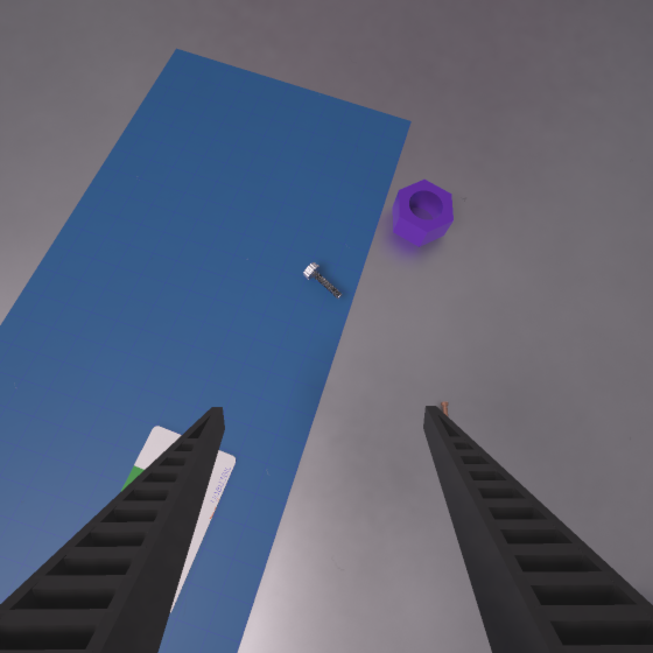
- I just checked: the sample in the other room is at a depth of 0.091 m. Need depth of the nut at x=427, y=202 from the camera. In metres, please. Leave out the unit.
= 0.304
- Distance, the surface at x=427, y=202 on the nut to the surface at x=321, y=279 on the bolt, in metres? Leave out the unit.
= 0.102
